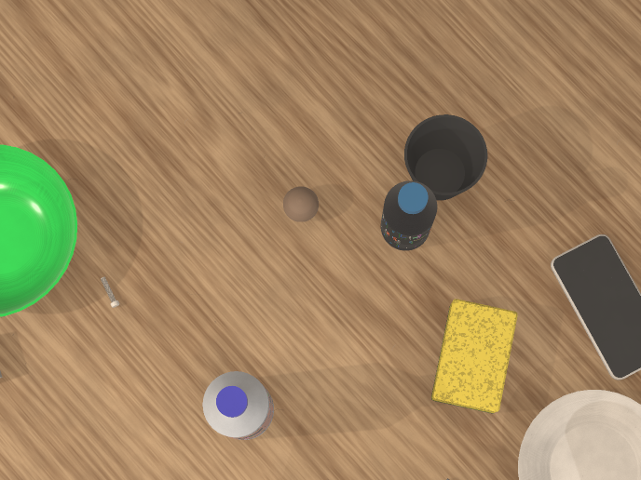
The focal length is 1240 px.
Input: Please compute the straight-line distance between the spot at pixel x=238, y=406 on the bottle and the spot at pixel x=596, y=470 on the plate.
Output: 41 cm.
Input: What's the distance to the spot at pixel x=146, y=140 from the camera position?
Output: 141 cm.
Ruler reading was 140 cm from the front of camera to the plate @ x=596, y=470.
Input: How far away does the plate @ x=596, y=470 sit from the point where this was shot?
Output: 140 cm.
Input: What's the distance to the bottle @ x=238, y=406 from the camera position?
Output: 126 cm.
